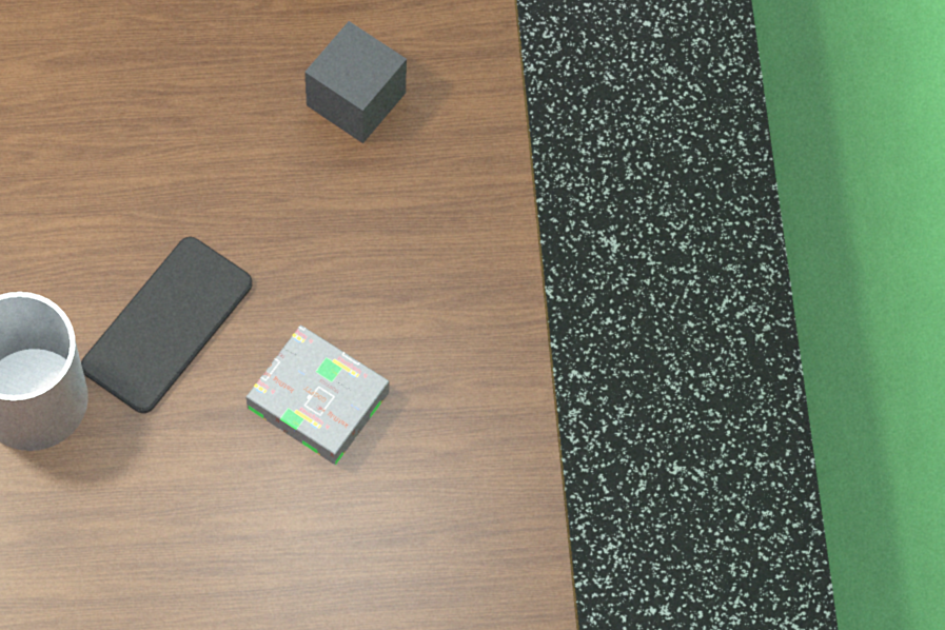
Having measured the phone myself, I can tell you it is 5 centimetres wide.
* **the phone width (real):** 5 centimetres
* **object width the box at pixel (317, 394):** 6 centimetres
